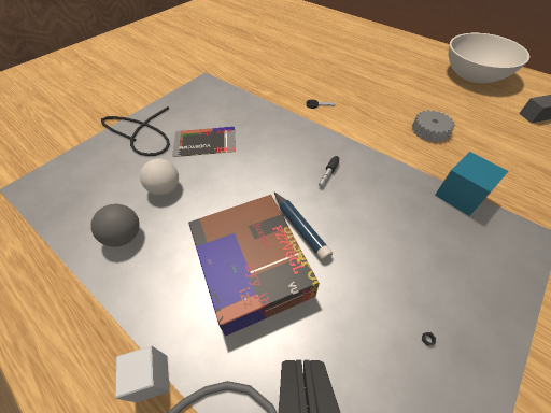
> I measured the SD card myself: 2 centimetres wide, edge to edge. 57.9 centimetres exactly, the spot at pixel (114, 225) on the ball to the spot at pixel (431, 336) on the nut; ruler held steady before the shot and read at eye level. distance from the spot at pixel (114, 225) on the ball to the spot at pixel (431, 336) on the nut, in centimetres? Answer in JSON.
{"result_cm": 57.9}
